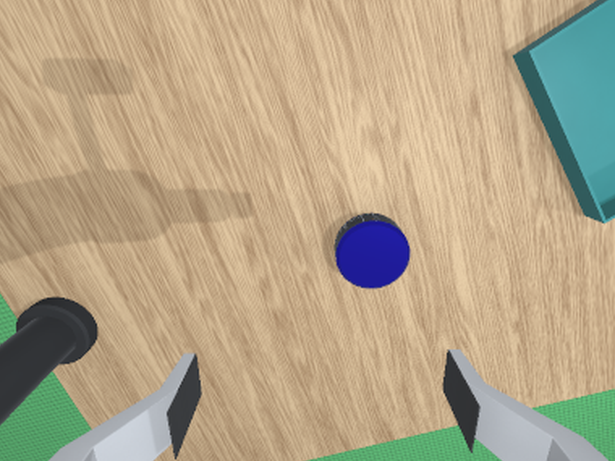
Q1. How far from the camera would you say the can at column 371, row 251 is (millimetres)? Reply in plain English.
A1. The camera is 365 millimeters from the can at column 371, row 251.

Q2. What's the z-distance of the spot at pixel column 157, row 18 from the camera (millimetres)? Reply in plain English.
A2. Around 316 millimeters.

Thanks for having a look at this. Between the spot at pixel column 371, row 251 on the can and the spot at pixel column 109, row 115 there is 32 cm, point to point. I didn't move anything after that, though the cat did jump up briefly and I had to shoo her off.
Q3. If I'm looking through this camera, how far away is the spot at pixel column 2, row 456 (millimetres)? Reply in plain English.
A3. It's 1778 millimeters away.

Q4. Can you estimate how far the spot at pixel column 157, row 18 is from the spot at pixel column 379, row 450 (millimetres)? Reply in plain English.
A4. It comes to 1977 millimeters.

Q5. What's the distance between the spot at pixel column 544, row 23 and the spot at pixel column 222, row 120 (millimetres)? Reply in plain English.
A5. It comes to 346 millimeters.

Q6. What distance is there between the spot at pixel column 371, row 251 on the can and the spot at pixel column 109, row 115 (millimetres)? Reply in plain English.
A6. From what you told me, 320 millimeters.

